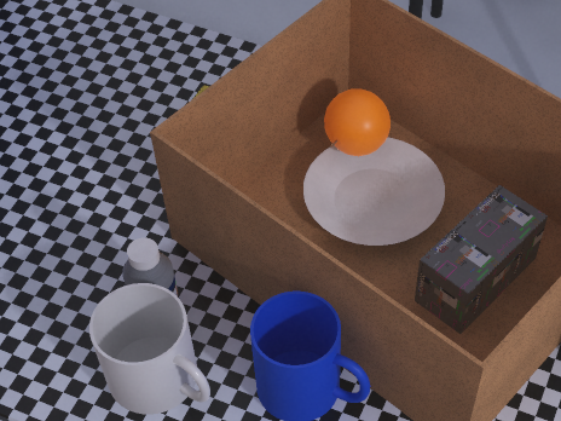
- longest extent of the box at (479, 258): 151 mm
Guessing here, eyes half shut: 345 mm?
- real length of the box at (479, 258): 151 mm
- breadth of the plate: 158 mm
